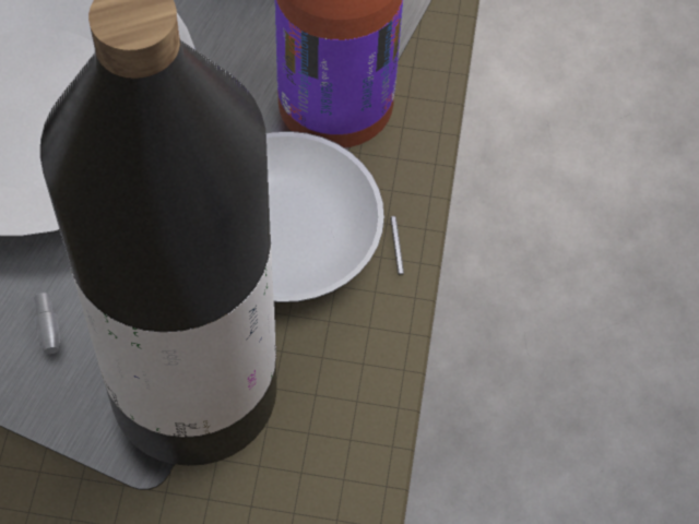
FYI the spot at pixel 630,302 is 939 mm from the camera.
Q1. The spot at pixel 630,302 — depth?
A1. 939 mm

